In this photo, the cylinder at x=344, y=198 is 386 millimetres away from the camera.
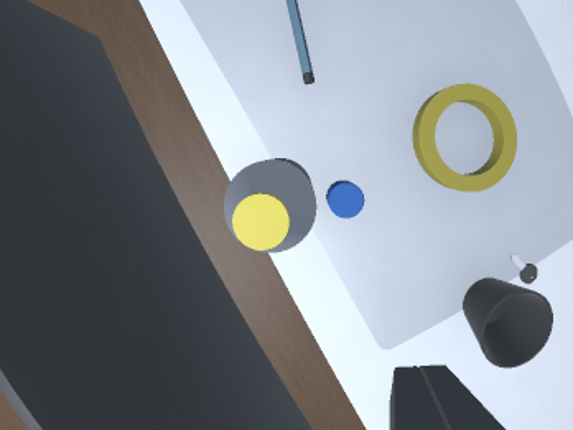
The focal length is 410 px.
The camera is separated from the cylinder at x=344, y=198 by 386 millimetres.
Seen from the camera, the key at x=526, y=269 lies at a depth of 422 millimetres.
